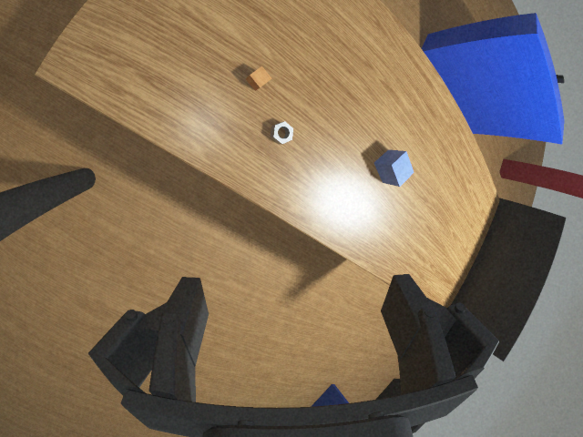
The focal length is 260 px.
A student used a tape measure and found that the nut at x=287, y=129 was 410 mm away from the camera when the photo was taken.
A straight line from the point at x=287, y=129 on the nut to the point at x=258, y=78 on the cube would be 96 mm long.
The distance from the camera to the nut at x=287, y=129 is 410 mm.
